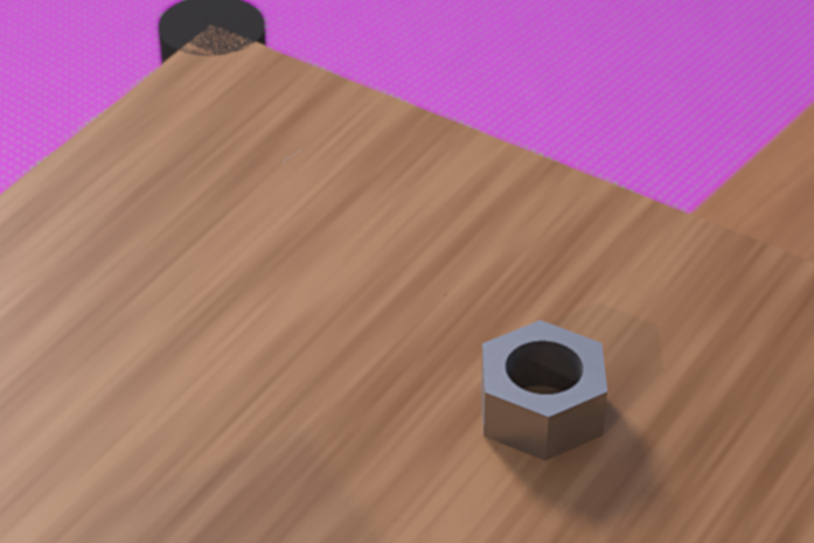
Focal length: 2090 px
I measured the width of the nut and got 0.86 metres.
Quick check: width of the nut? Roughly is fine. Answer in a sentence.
Roughly 0.02 metres. The 0.86 metres figure must have the wrong number or unit.
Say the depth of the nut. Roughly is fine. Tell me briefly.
Around 0.34 metres.
